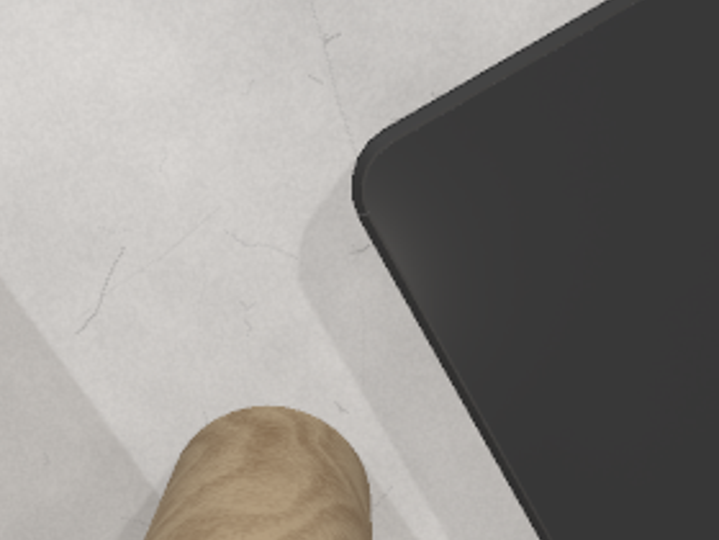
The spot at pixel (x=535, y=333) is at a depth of 17.7 centimeters.
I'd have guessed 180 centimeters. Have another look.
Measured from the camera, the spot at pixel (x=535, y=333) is 17.7 centimeters away.
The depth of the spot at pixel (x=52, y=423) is 18.8 centimeters.
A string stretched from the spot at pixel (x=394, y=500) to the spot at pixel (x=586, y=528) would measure 3.3 centimeters.
